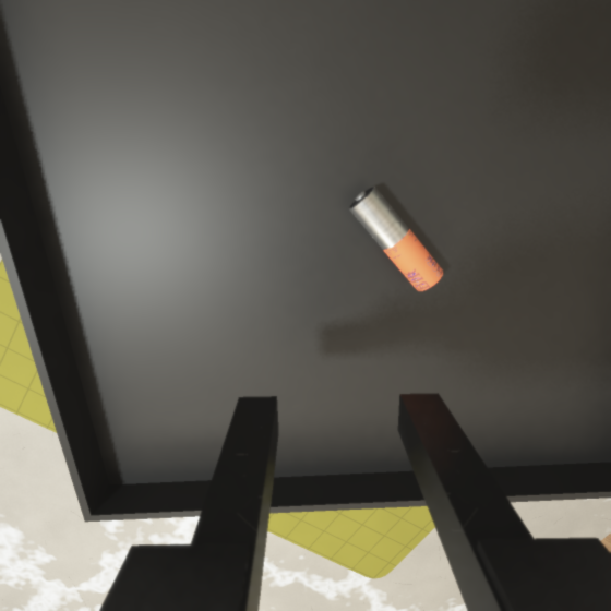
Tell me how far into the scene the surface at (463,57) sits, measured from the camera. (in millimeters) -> 152 millimetres
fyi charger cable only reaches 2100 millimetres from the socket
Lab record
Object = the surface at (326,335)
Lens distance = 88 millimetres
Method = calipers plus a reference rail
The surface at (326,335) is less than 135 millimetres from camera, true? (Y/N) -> Y
